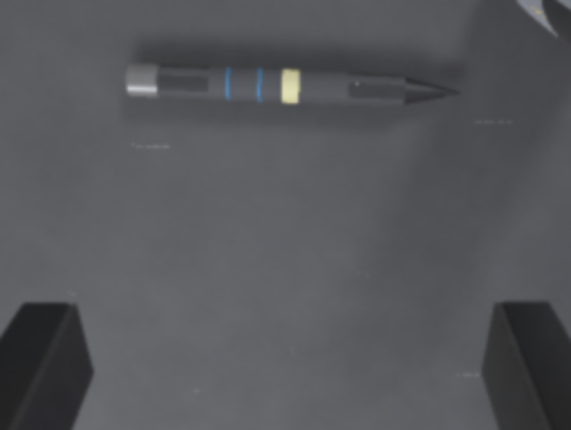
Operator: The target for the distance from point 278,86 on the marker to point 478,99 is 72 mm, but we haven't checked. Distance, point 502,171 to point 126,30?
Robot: The vector from point 502,171 to point 126,30 has a length of 177 mm.
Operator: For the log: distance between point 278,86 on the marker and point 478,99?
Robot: As the crow flies, point 278,86 on the marker to point 478,99 is 87 mm.
